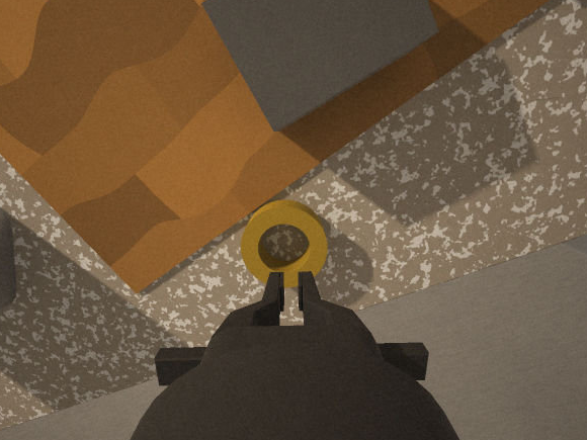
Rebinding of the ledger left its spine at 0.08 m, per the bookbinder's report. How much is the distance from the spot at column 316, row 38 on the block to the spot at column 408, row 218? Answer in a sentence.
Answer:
A straight line from the spot at column 316, row 38 on the block to the spot at column 408, row 218 would be 0.12 m long.
